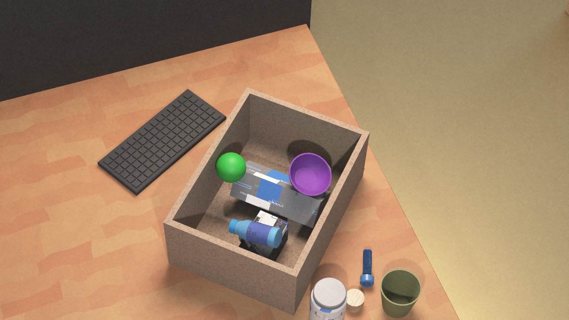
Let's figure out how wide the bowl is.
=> 0.1 metres
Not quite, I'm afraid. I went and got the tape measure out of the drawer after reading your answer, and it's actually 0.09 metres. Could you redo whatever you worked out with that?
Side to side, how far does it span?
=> 0.09 metres
